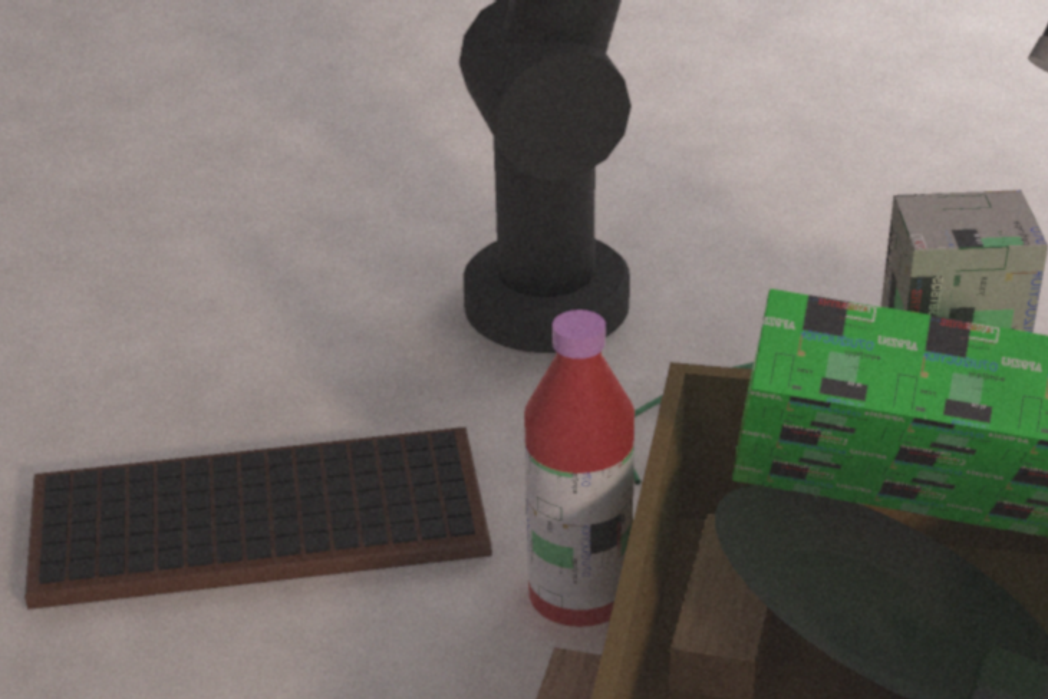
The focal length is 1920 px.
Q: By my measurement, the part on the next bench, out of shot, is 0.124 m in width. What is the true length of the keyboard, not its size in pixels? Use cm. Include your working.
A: Distance from the camera ~ 127.5 cm
Opposite edges: (30, 541), (479, 490)
Span in pixels = sqrt((479 - 30)**2 + (541 - 490)**2) = 452 px
Physical span = distance from the camera * span in pixels / focal length = 127.5 * 452 / 1920 = 30.0 cm
